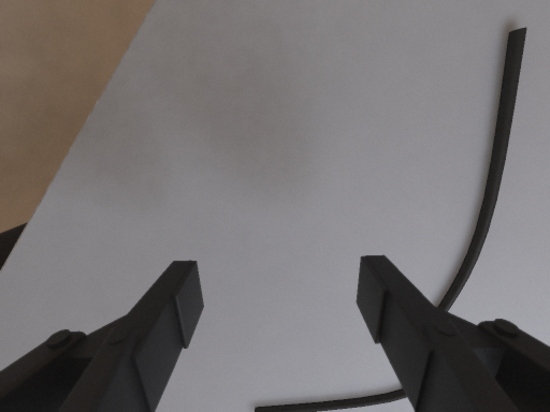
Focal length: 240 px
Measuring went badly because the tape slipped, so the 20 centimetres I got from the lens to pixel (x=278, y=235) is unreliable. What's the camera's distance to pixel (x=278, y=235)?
Roughly 15 centimetres from the viewpoint.

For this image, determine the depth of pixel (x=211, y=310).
Its depth is about 17 centimetres.

